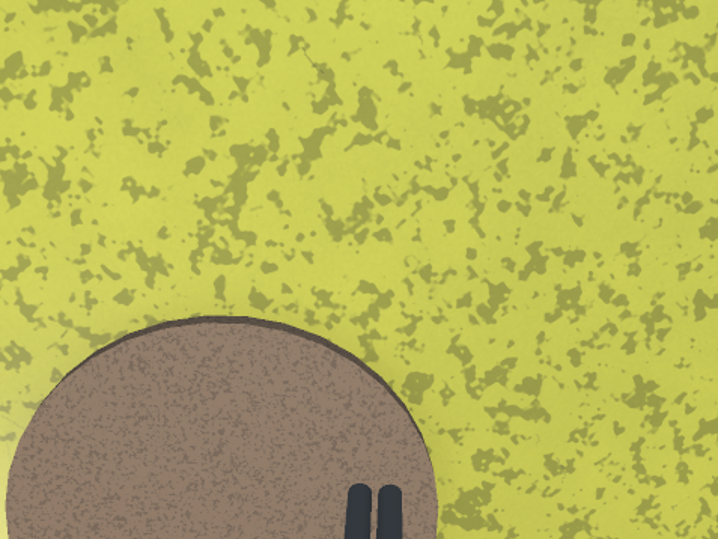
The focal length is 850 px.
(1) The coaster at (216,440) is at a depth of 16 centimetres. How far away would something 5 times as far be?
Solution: 80 centimetres
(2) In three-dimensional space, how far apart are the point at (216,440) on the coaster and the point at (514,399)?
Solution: 5.7 centimetres
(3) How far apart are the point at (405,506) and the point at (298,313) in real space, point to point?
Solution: 4.4 centimetres
